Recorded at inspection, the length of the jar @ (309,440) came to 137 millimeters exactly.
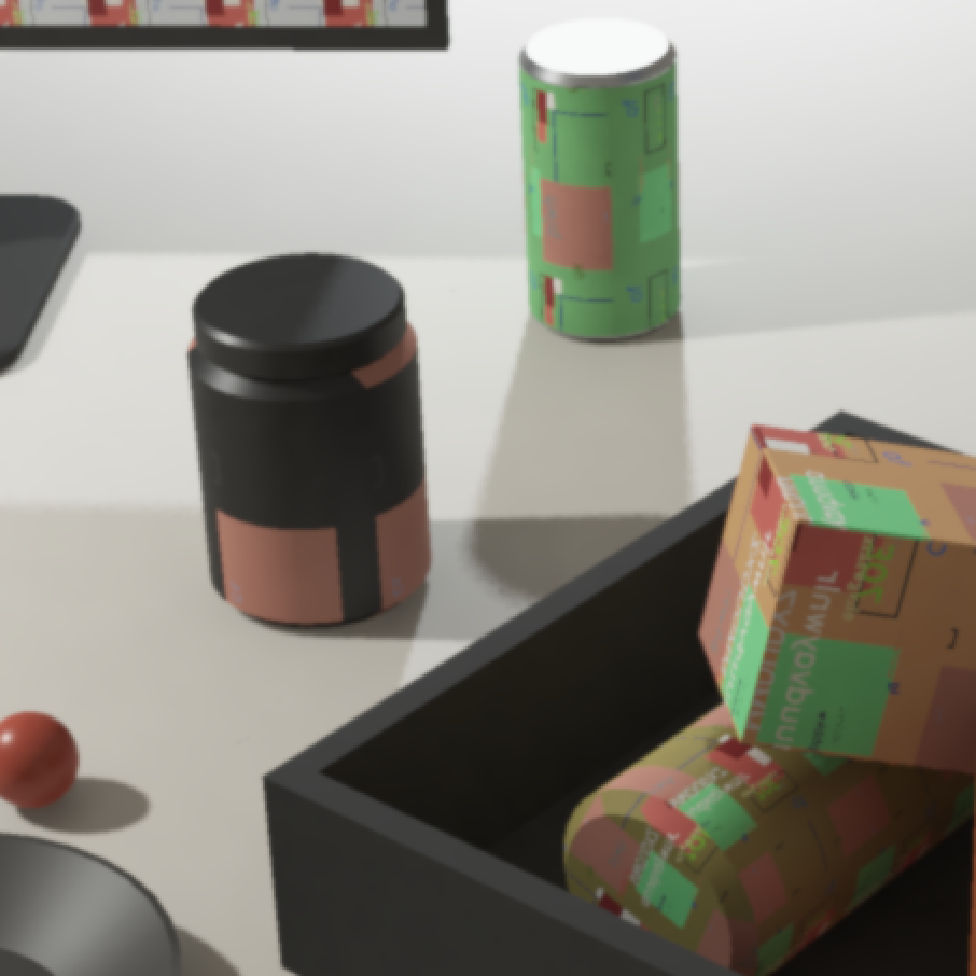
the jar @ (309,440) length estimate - 137 millimeters
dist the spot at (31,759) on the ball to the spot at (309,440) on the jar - 159 millimeters
